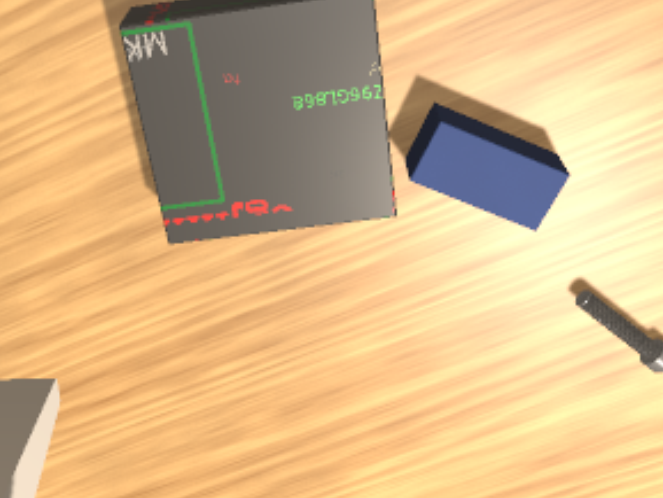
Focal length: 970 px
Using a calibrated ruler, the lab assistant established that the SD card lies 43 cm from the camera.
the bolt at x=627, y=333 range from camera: 40 cm
